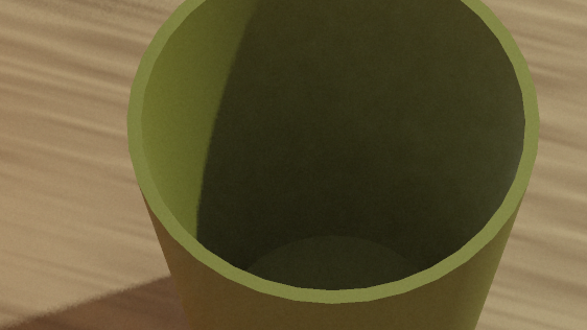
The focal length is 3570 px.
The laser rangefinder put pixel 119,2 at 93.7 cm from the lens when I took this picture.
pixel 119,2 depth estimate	93.7 cm
